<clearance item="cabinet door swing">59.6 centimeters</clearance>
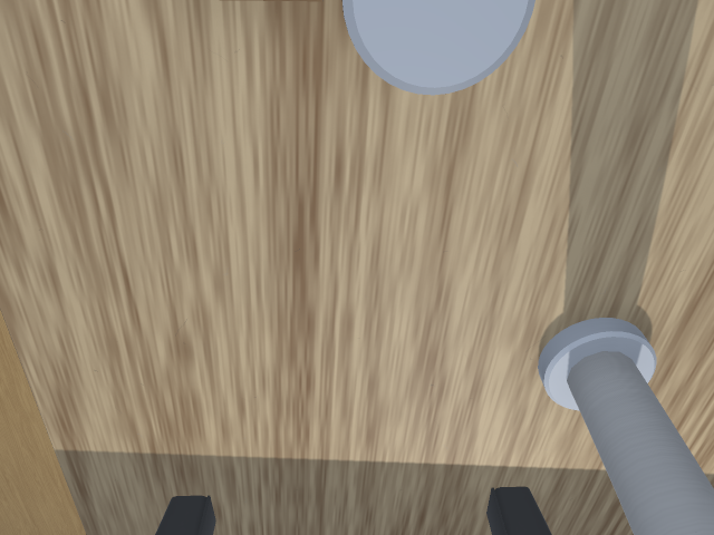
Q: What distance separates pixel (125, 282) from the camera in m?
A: about 0.398 metres
